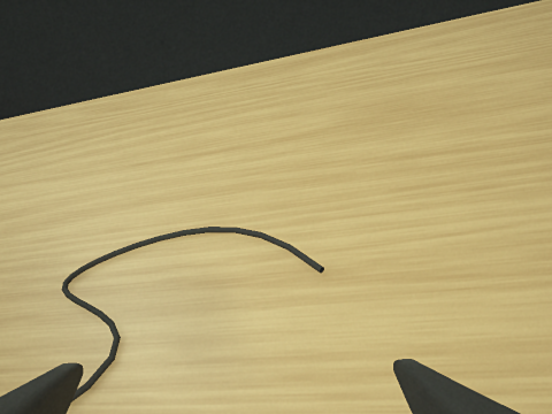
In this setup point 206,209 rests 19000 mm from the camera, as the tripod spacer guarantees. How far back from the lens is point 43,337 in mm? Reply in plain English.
272 mm, roughly.
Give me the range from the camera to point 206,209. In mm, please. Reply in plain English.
About 312 mm, going by the photo. Is 19000 mm a typo?
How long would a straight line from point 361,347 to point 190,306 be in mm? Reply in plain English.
Around 90 mm, point to point.
